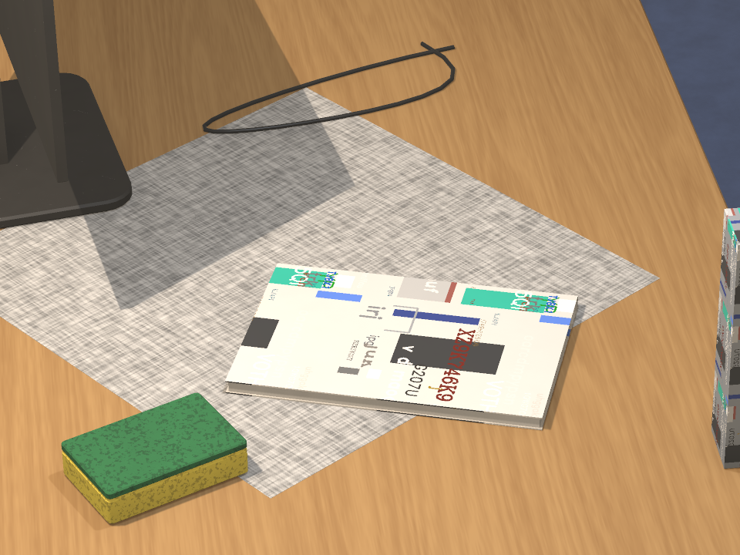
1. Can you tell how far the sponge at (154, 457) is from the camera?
~2.11 m.
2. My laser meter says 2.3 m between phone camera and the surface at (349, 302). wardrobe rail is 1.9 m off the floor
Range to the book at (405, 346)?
~2.25 m.
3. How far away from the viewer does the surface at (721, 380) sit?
~2.12 m.
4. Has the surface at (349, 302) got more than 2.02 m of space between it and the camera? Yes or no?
Yes.
